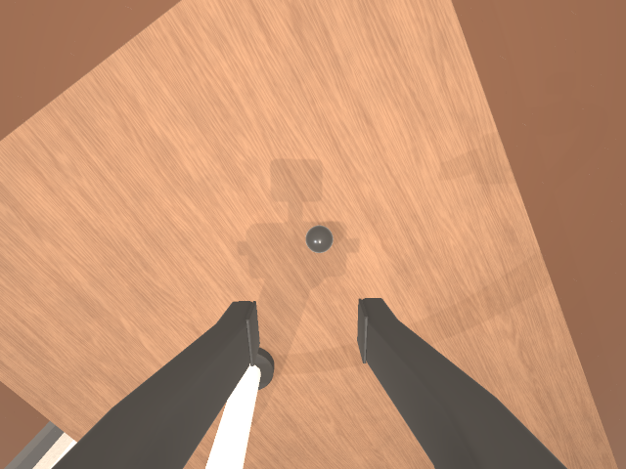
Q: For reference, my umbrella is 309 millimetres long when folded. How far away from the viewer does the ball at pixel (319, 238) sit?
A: 382 millimetres
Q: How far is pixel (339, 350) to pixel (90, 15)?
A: 1551 millimetres
